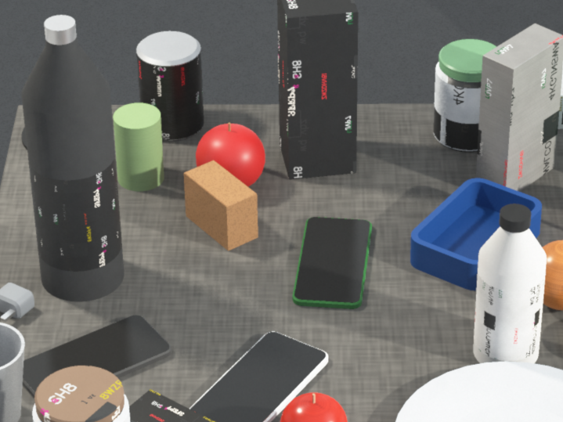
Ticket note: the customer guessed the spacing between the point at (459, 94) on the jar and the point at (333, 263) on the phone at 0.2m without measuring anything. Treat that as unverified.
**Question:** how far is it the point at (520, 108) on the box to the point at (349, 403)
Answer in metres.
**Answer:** 0.4m

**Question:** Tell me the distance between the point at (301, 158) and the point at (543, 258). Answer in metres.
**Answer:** 0.4m

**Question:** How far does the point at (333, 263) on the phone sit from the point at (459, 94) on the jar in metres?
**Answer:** 0.3m

